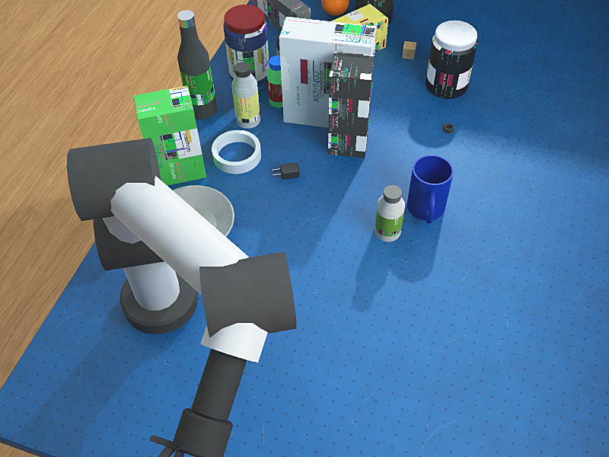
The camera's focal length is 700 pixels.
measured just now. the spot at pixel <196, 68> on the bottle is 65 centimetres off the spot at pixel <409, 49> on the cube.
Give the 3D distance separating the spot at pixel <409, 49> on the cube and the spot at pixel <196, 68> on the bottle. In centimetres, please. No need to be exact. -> 65
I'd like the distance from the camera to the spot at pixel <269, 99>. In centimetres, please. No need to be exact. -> 196
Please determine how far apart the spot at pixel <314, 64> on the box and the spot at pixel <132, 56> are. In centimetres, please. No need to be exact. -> 228
